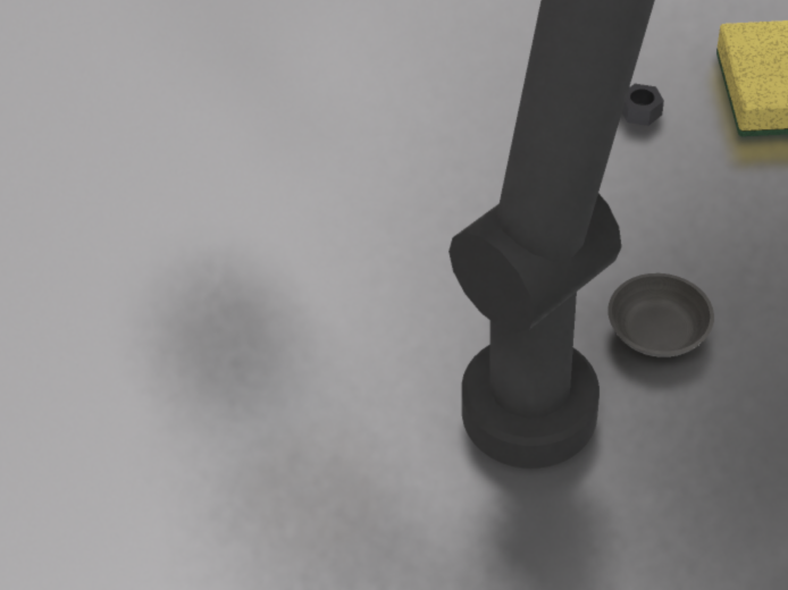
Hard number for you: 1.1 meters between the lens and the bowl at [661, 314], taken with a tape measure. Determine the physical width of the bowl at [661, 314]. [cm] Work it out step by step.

Distance from the camera ≈ 110.0 cm, as given
Opposite edges: (609, 315), (713, 315)
Apparent size = 713 − 609 = 104 px
Focal length ≈ 1490 px
Real size = distance from the camera × apparent size / focal length = 110.0 × 104 / 1490 = 7.7 cm
